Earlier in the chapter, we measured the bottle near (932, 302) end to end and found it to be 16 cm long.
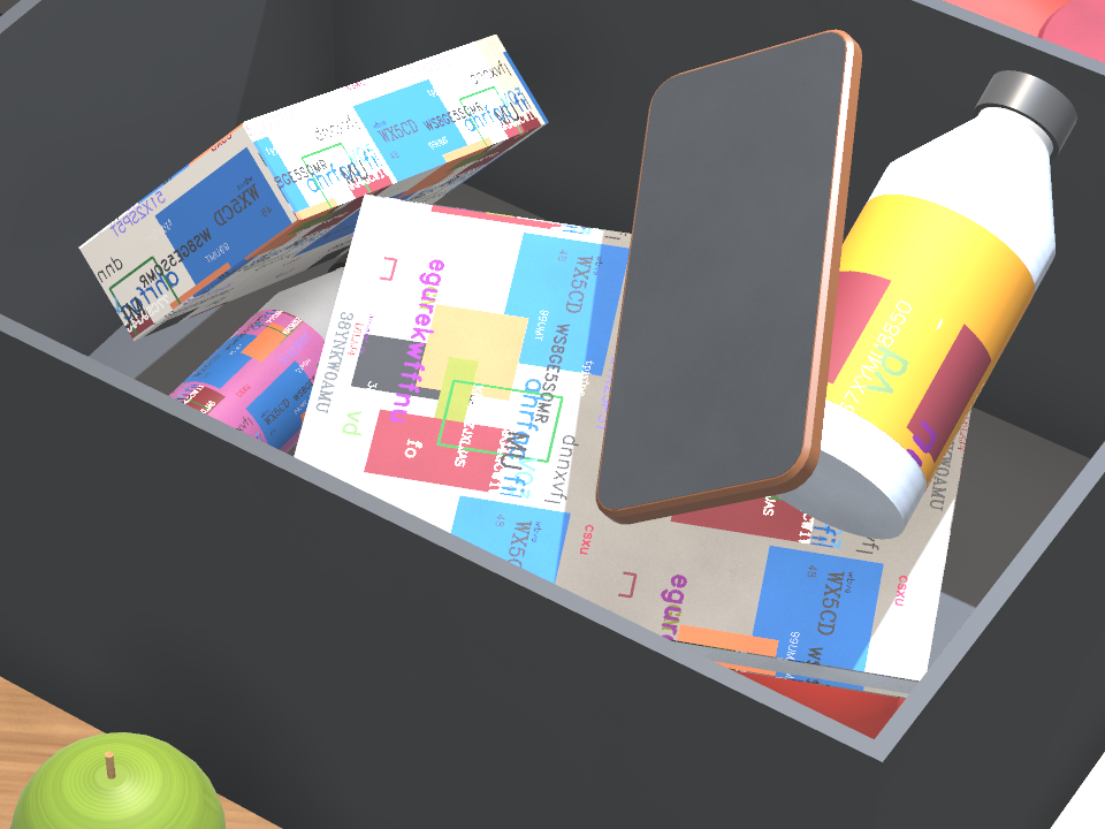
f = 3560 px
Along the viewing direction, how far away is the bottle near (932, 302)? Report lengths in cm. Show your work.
True size = 16.0 cm (as stated)
Edges: (803, 512), (1042, 80)
Size in the image = sqrt((1042 - 803)**2 + (512 - 80)**2) = 494 px
Distance = focal length * true size / size in the image = 3560 * 16.0 / 494 = 115.3 cm
